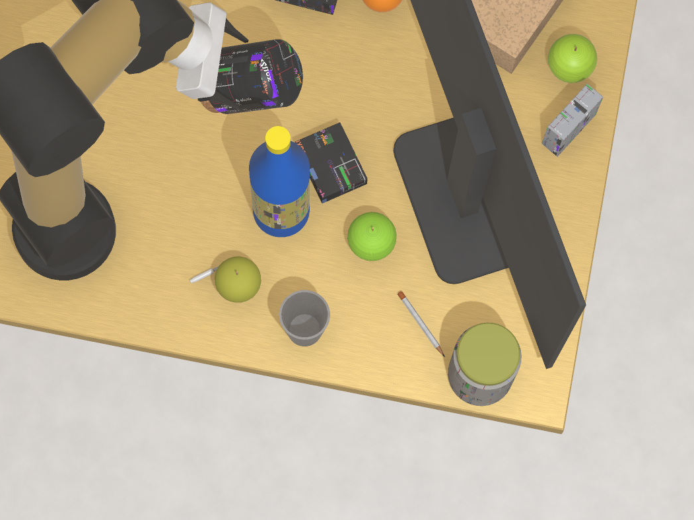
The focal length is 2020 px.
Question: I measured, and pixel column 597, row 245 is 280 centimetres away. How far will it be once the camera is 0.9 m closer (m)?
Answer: 1.9 m.

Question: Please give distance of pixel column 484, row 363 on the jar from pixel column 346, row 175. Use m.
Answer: Approx. 0.28 m.

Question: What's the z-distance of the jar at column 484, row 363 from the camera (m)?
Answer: Approx. 2.05 m.

